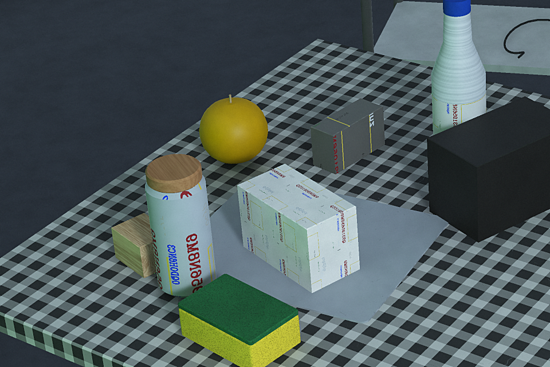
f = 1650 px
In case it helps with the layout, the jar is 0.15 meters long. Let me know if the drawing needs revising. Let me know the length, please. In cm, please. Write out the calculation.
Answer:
Real span = 15.0 cm (your figure)
So the length is 15.0 cm.
